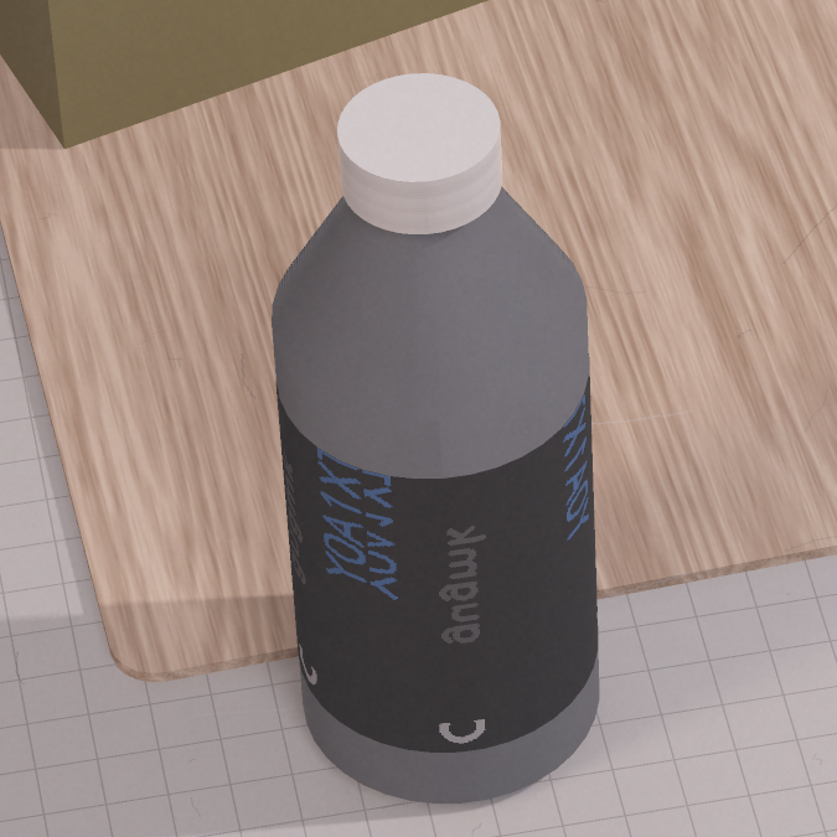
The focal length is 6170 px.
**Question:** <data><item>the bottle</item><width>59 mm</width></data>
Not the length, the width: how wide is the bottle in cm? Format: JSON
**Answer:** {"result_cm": 5.9}

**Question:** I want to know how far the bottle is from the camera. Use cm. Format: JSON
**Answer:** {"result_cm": 115.7}

